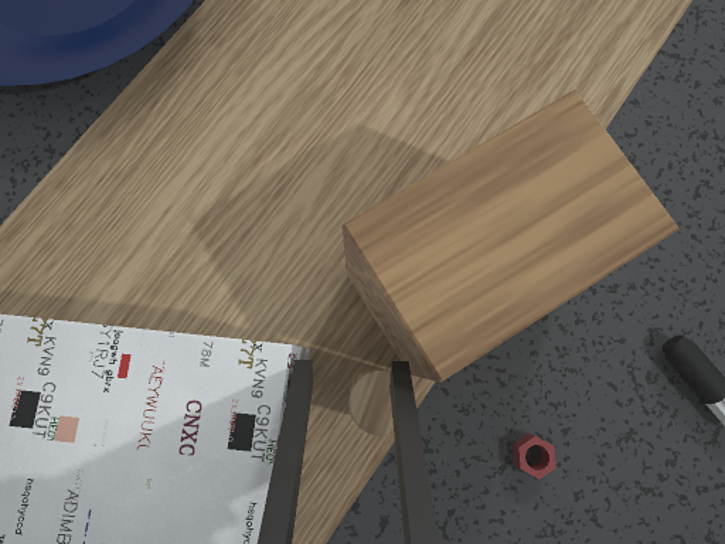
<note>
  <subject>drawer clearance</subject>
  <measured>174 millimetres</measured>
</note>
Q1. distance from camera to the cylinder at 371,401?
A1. Maybe 180 millimetres.

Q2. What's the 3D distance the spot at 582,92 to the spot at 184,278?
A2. I'd say 230 millimetres.

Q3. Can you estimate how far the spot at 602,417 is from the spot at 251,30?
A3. That's roughly 269 millimetres.

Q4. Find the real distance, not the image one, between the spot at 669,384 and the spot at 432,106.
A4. 182 millimetres

